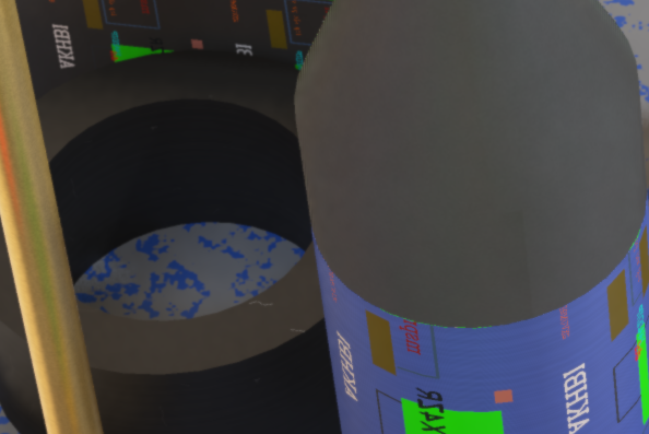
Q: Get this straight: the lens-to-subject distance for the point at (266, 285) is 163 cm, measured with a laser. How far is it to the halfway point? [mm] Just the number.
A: 815
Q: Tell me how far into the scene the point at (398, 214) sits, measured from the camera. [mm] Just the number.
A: 1340
